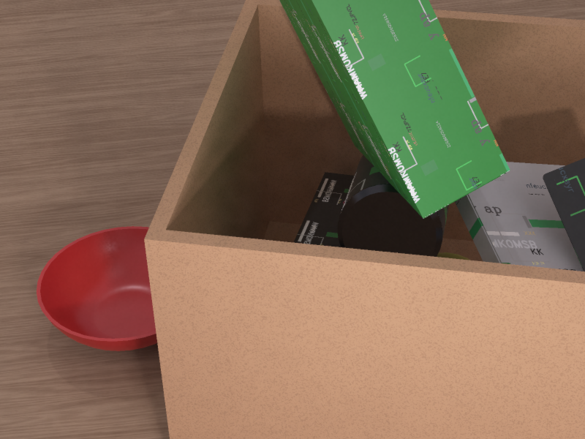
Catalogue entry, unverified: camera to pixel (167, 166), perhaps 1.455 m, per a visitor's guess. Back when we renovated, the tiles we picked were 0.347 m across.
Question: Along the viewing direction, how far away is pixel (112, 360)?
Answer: About 1.081 m

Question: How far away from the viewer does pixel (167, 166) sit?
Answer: About 1.277 m

